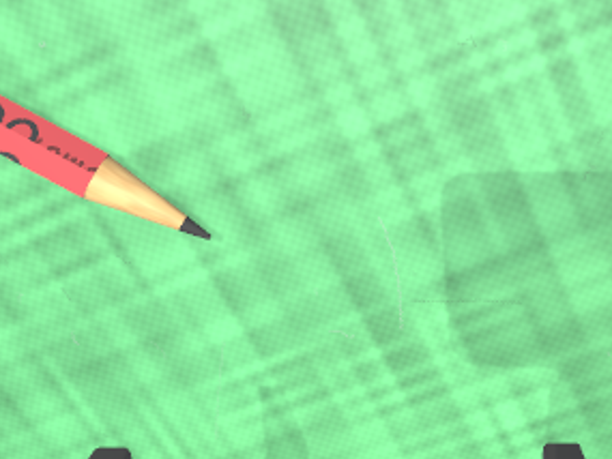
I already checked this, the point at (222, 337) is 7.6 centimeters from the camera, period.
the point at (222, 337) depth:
7.6 centimeters
